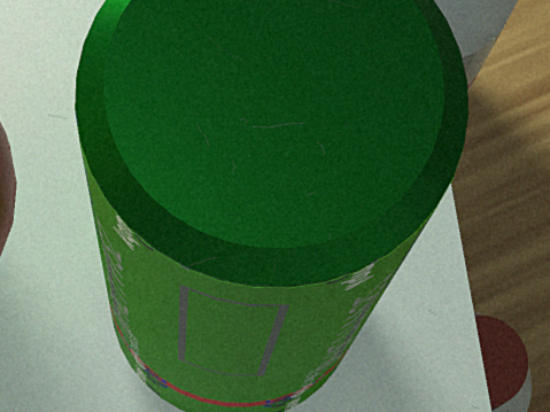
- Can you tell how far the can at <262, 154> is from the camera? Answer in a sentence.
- The camera sees the can at <262, 154> at a depth of 7.5 in.
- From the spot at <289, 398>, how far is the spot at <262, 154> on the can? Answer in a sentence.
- Measured in 3D, the distance from the spot at <262, 154> on the can to the spot at <289, 398> is 4.4 in.
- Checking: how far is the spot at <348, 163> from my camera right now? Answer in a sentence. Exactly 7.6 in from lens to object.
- The range from the camera to the spot at <348, 163> is 7.6 in.
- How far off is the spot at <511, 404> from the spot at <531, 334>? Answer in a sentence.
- A string stretched from the spot at <531, 334> to the spot at <511, 404> would measure 4.8 in.
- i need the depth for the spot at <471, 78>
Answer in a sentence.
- The distance between the lens and the spot at <471, 78> is 22.2 in.
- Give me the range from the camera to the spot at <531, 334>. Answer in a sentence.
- The camera is separated from the spot at <531, 334> by 24.4 in.
